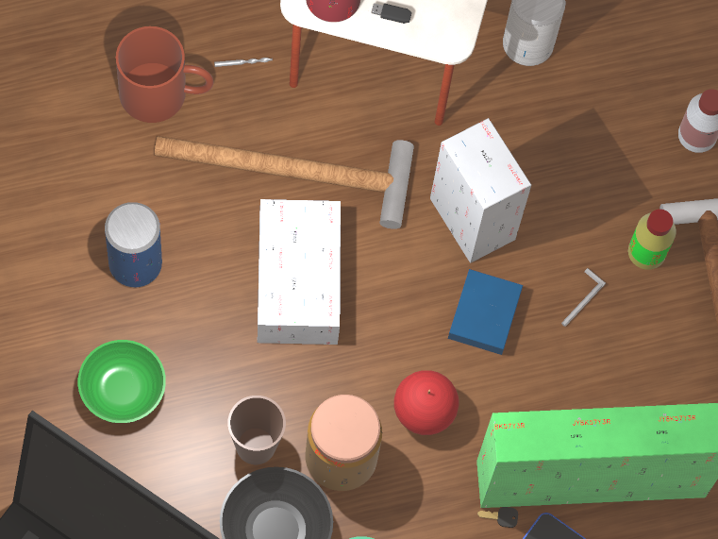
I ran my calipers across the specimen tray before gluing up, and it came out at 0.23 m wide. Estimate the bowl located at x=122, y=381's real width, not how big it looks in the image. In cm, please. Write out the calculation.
Depth ≈ 298.9 cm
Opposite edges: (78, 381), (165, 381)
Span in the image = 165 - 78 = 87 px
Focal length ≈ 2470 px
Actual span = depth · span in the image / focal length = 298.9 · 87 / 2470 = 10.5 cm
